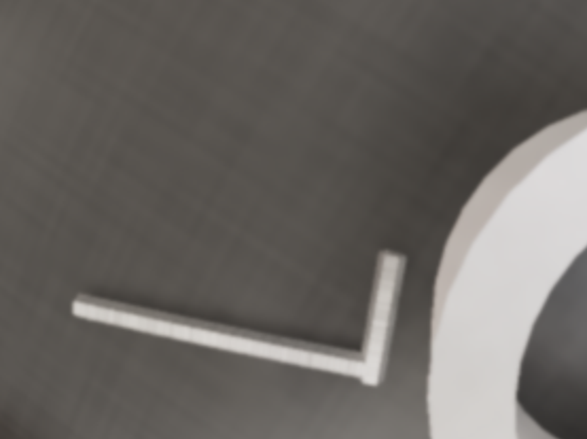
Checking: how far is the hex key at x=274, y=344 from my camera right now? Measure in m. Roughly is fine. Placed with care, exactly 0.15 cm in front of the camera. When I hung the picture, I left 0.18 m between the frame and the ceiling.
Roughly 0.15 m. The 0.15 cm figure must have the wrong number or unit.
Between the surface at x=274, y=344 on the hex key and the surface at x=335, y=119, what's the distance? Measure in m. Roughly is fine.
~0.05 m
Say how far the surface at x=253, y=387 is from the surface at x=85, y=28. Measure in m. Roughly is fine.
~0.1 m
